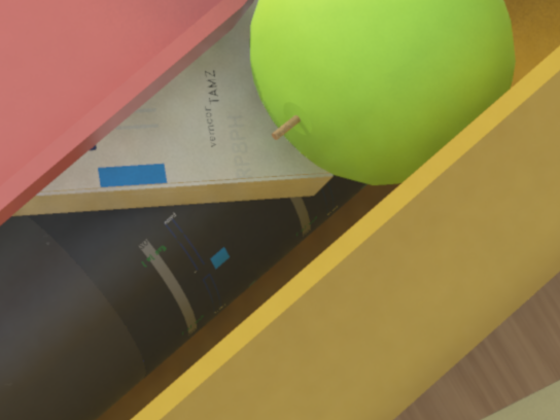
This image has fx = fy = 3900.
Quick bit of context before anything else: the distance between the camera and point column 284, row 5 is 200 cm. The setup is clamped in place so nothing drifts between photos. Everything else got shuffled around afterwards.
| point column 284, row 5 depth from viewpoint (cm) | 200 |
